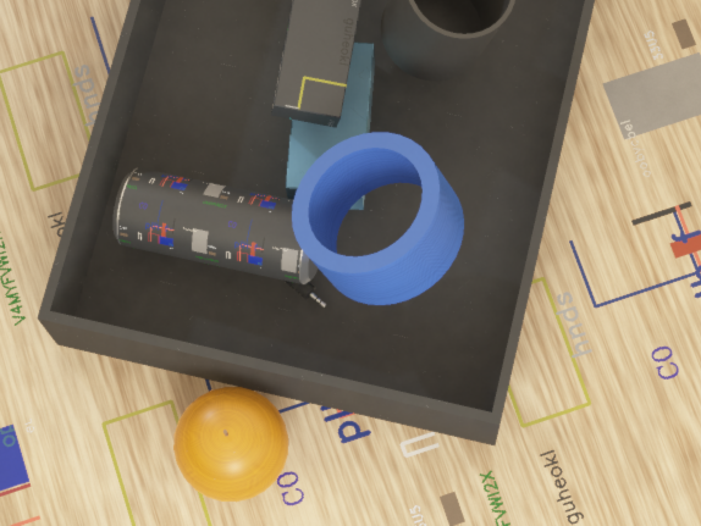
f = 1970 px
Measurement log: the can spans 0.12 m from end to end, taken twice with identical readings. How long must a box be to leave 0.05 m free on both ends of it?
0.22 m.
